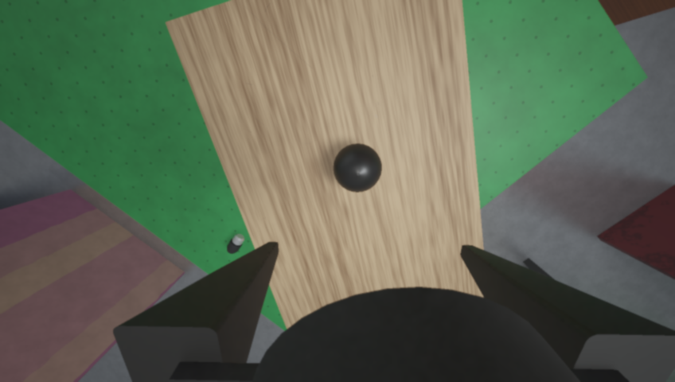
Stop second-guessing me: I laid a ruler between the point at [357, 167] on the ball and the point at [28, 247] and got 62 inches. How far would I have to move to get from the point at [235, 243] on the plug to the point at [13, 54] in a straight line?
15.6 inches

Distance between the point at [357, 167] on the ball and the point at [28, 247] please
62 inches

